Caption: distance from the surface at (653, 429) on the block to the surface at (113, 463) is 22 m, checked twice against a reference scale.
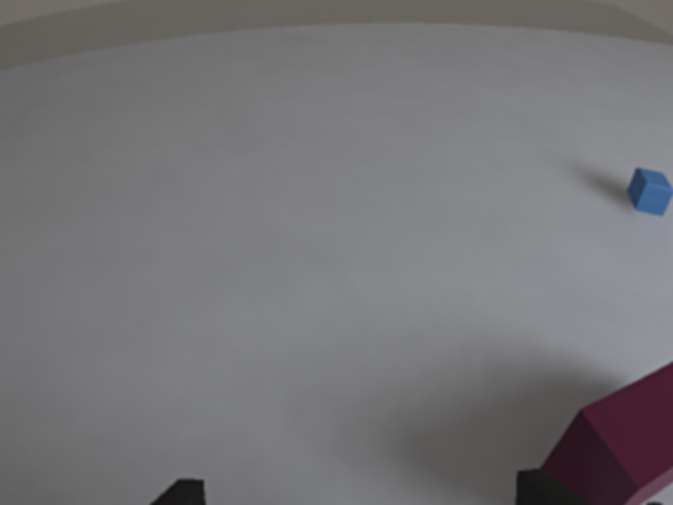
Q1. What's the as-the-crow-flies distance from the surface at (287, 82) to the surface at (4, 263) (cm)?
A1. Roughly 31.5 centimetres.

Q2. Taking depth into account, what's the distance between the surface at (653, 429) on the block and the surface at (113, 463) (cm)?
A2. That 22 m doesn't fit this picture. I'd estimate 21.9 centimetres.

